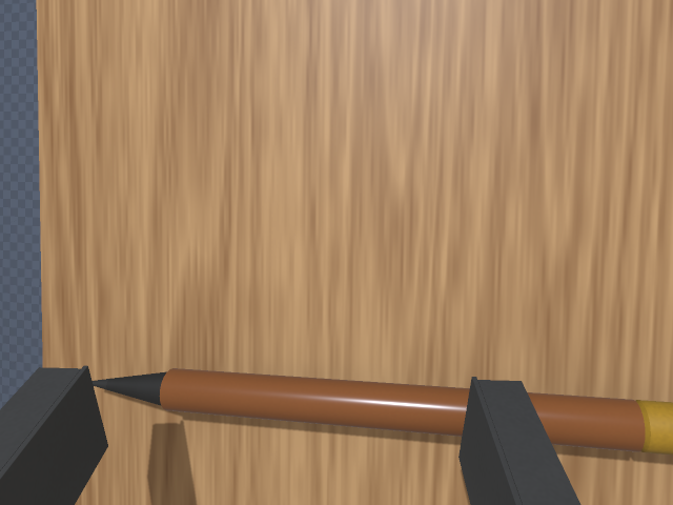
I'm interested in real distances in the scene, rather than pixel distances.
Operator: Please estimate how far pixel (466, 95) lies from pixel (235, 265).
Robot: ~7 centimeters
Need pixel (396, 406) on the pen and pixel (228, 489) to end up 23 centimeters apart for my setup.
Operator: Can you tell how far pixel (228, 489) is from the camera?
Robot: ~12.8 centimeters
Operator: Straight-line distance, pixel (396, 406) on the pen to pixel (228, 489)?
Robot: ~5.5 centimeters
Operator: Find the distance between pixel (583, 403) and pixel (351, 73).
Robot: ~9.1 centimeters
